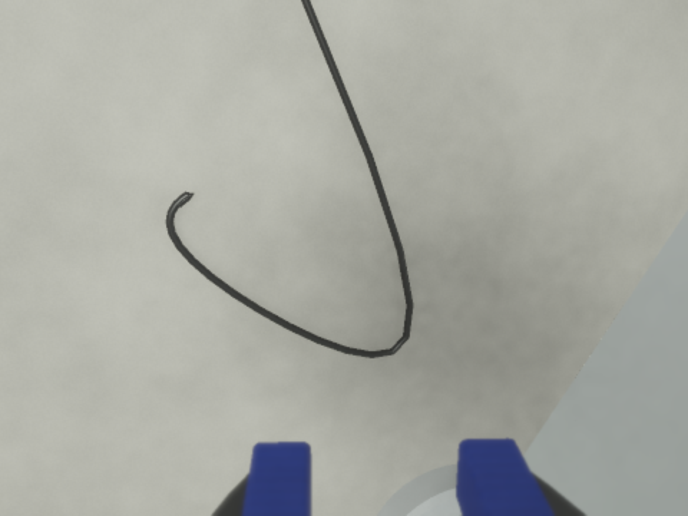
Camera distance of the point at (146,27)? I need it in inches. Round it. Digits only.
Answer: 10
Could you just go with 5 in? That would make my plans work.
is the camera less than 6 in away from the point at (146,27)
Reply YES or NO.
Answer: NO
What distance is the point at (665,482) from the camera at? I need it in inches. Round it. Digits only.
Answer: 51
